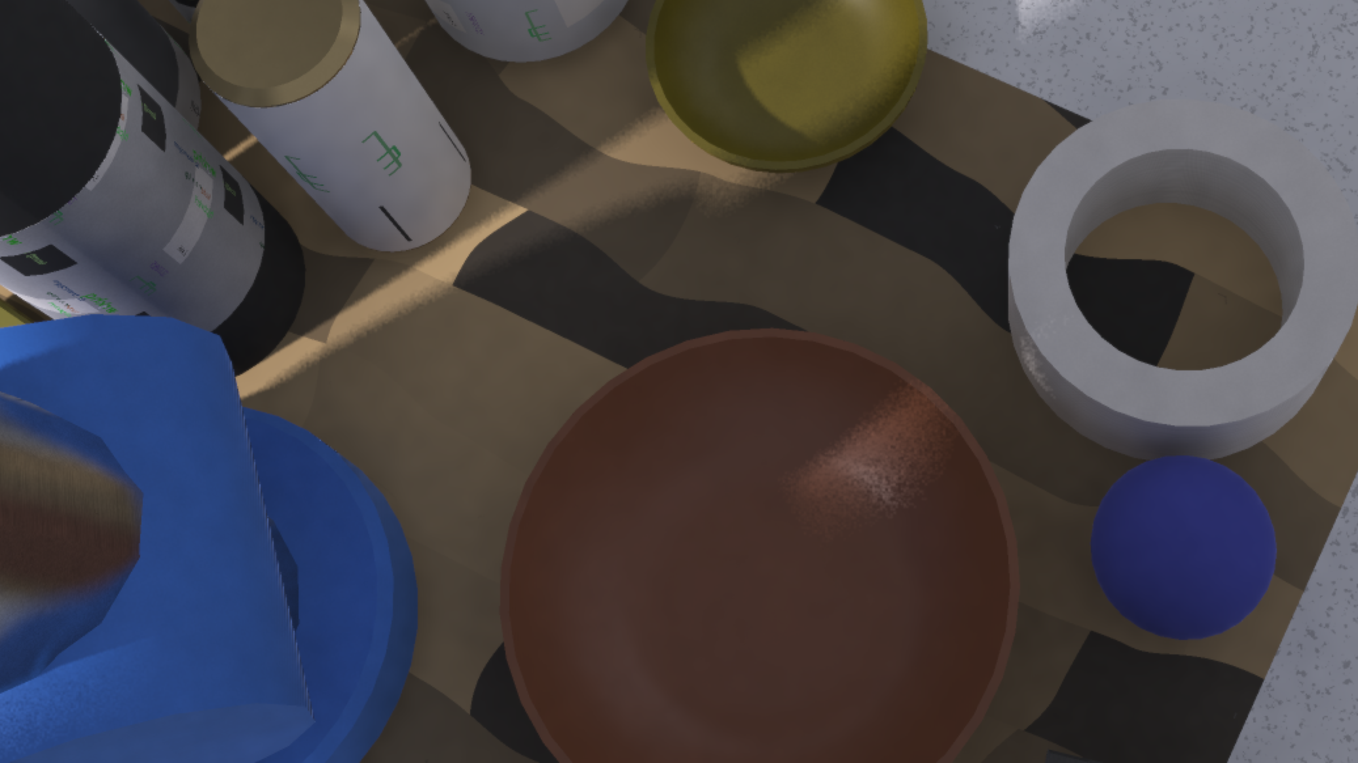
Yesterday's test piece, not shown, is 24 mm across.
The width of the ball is 56 mm.
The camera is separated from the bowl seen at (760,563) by 610 mm.
